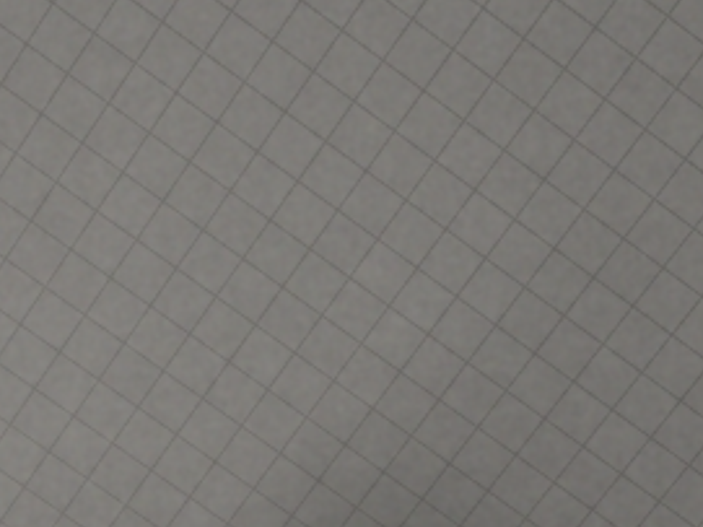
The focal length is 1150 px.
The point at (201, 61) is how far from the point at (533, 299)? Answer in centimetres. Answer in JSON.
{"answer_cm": 11.8}
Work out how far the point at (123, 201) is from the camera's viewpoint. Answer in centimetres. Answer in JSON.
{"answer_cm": 34.9}
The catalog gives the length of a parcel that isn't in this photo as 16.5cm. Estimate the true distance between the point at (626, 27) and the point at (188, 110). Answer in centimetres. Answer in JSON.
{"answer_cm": 12.8}
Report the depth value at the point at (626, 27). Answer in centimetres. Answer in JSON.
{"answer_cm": 31.7}
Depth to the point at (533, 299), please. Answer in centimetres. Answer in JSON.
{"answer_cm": 33.6}
